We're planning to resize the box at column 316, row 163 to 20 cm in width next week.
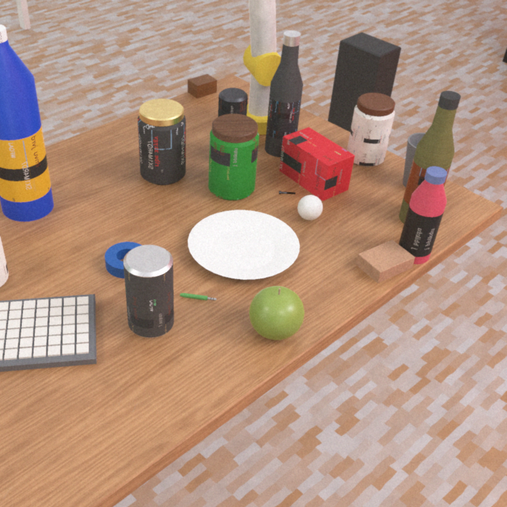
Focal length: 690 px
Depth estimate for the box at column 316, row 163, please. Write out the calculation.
True size ≈ 9.6 cm
Edges: (301, 186), (330, 140)
Apparent size = √((330 − 301)² + (186 − 140)²) = 54 px
Distance = focal length × true size / apparent size = 690 × 9.6 / 54 = 122.7 cm
